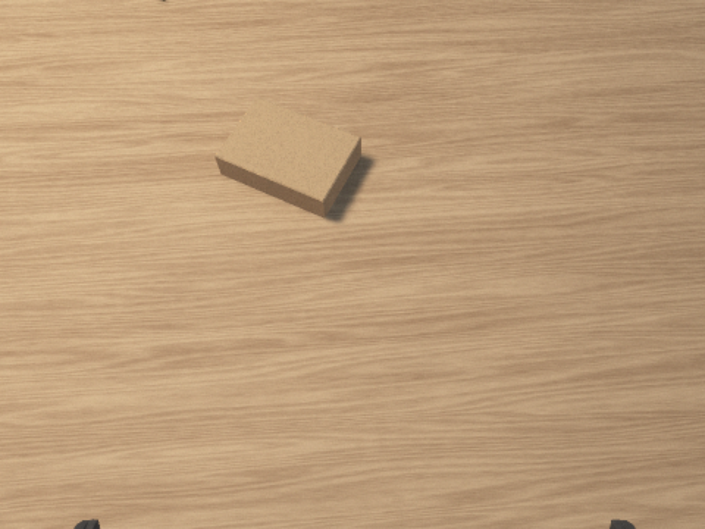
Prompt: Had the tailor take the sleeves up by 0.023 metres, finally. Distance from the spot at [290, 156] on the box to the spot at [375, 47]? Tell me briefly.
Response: ~0.13 metres

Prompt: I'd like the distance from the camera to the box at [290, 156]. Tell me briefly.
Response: Somewhere near 0.364 metres.

